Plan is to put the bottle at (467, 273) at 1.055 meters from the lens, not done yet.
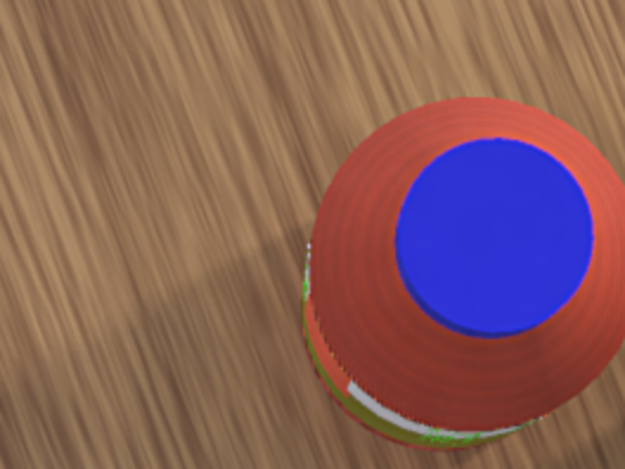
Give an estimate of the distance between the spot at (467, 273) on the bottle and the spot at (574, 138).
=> 0.051 meters
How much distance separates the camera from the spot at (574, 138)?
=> 0.528 meters
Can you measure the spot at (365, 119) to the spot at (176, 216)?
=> 0.042 meters
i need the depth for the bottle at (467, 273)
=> 0.487 meters
